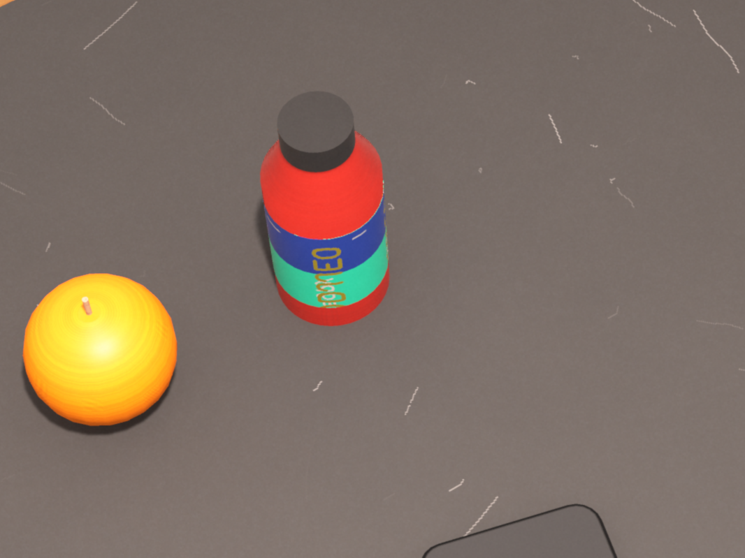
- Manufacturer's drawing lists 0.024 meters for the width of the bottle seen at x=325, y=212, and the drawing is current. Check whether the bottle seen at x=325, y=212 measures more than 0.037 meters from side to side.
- no
